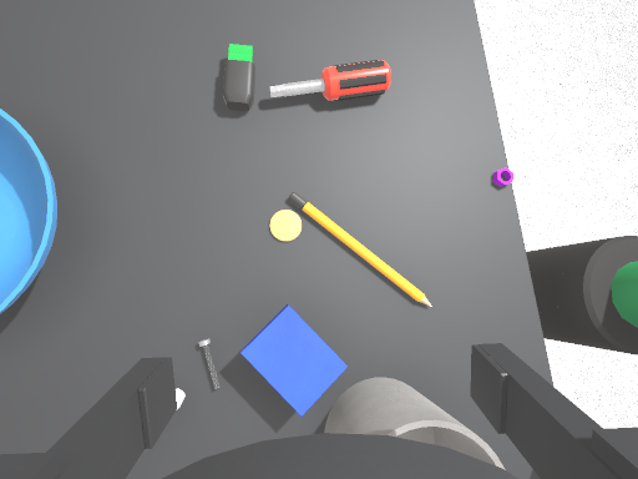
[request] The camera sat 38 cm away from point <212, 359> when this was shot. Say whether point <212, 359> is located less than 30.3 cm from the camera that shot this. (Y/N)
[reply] N
